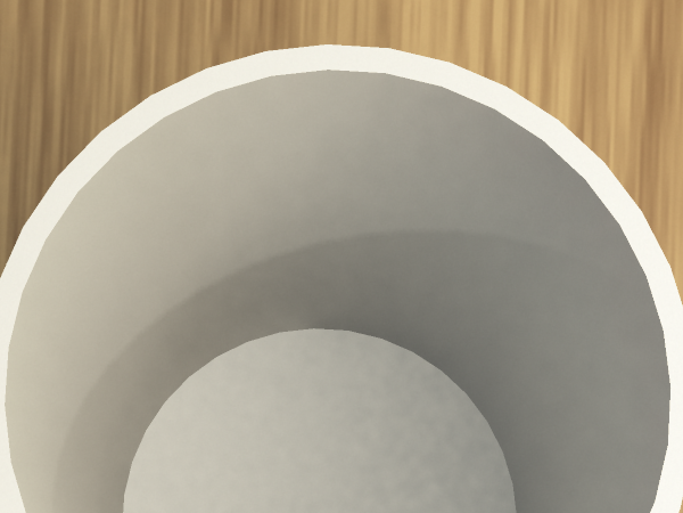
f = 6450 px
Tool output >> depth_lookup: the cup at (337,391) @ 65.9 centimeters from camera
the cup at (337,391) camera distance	65.9 centimeters
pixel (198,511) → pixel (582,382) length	5.8 centimeters
